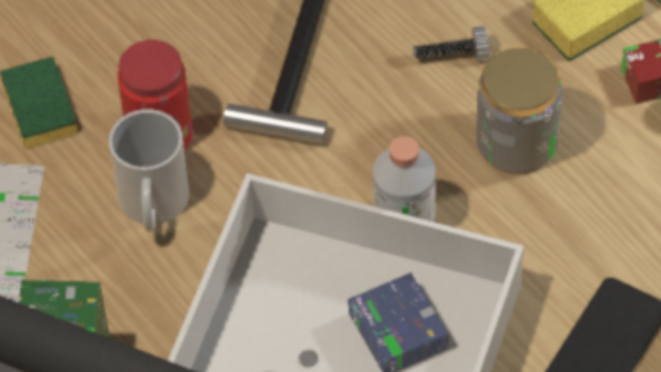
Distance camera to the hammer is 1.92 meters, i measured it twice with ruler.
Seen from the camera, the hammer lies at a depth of 1.92 meters.
